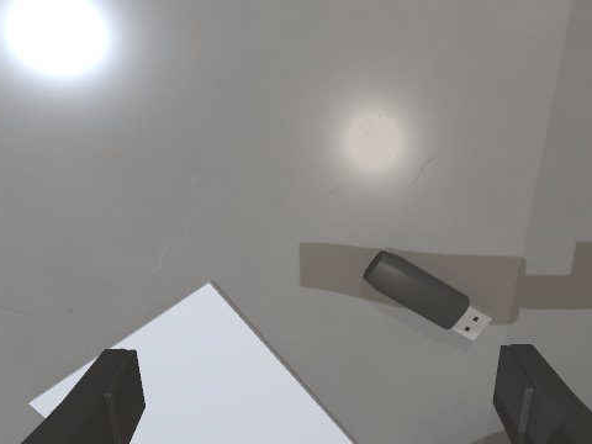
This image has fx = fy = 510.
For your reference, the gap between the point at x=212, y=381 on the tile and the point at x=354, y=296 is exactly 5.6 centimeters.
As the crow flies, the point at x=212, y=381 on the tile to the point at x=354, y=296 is 5.6 centimeters.
